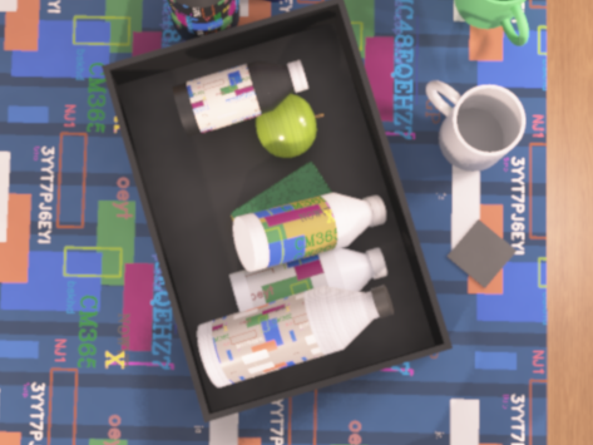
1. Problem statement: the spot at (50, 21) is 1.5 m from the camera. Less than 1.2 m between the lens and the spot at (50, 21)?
no
